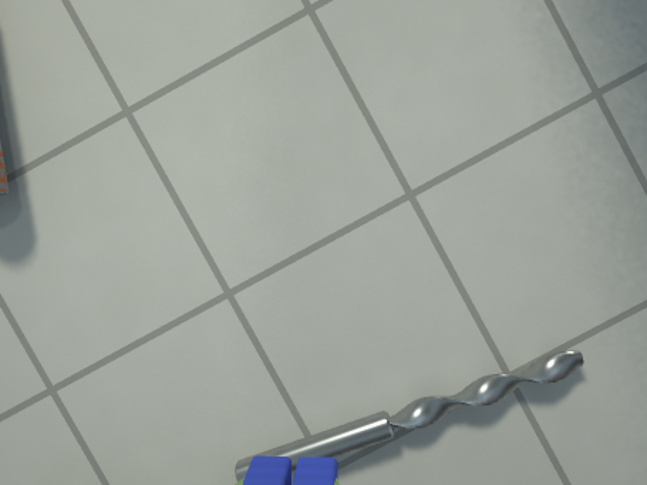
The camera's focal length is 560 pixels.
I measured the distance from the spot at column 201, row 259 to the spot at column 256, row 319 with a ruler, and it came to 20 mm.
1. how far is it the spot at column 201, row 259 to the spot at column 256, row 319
20 mm
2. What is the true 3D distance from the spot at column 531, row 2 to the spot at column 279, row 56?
61 mm
